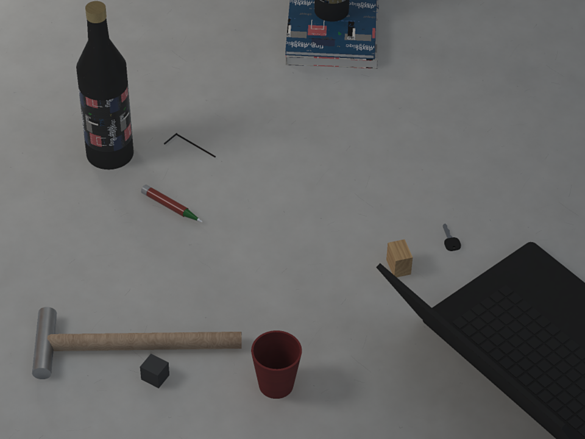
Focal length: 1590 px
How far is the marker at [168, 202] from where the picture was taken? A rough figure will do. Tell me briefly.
2.5 meters, roughly.
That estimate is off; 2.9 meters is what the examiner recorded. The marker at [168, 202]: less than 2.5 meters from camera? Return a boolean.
false
